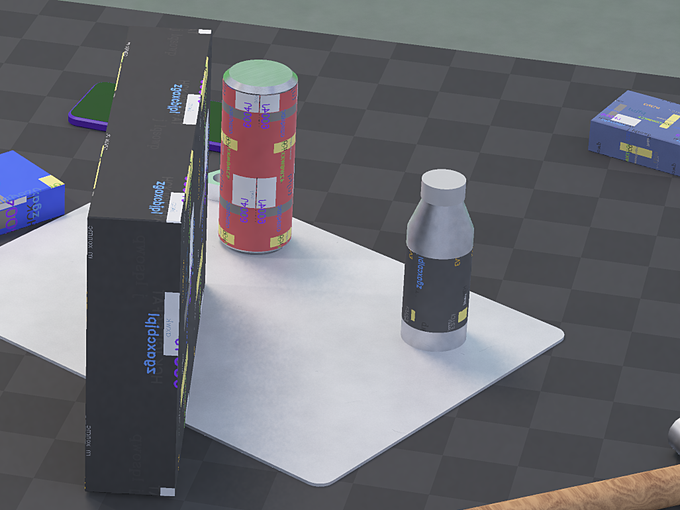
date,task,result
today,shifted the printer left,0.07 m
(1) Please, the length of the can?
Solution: 0.14 m
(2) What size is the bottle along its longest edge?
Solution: 0.13 m
